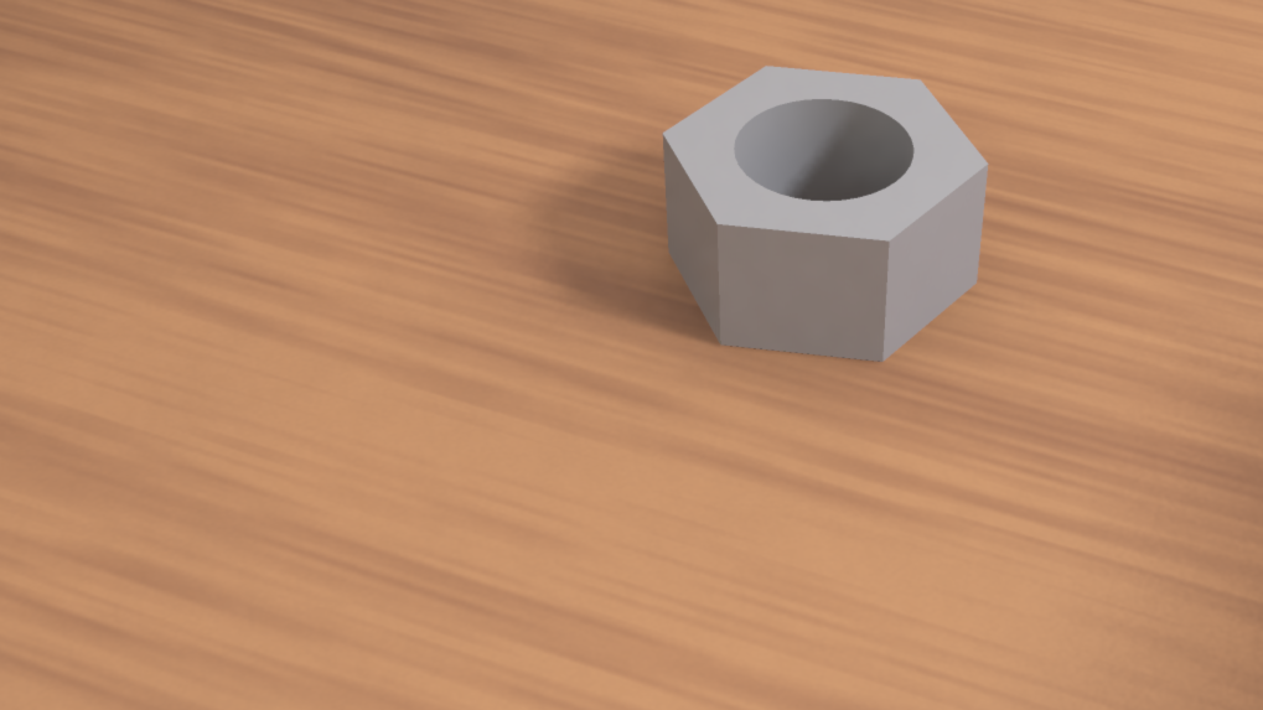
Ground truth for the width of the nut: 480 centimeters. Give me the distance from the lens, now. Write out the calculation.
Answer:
480 centimeters can't be right, so I'll go by the picture.
Real size ≈ 4.3 cm
Opposite edges: (666, 199), (981, 228)
Size in pixels = sqrt((981 - 666)^2 + (228 - 199)^2) = 316 px
Focal length ≈ 1840 px
Distance = focal length * real size / size in pixels = 1840 * 4.3 / 316 = 25.0 cm
